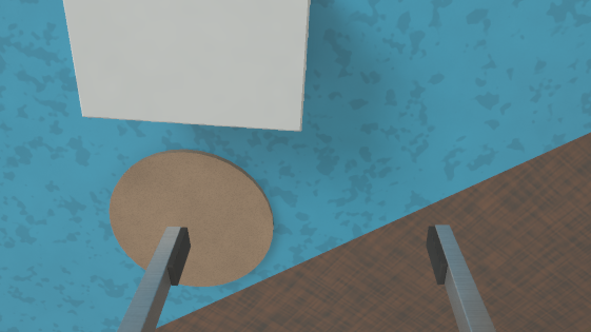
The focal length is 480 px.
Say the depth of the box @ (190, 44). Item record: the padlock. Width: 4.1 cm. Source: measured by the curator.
19.3 cm
